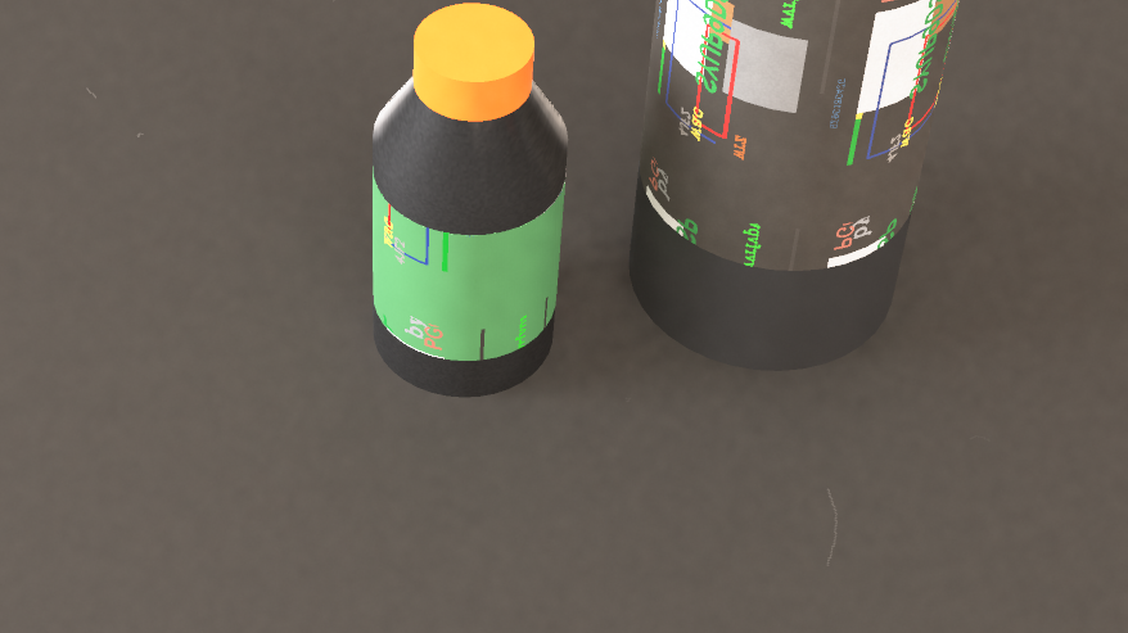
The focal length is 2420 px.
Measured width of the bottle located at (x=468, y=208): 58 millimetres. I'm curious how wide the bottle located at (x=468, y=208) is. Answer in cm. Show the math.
Actual size: about 5.8 cm, as given
No estimate is needed, so the answer is 5.8 cm.
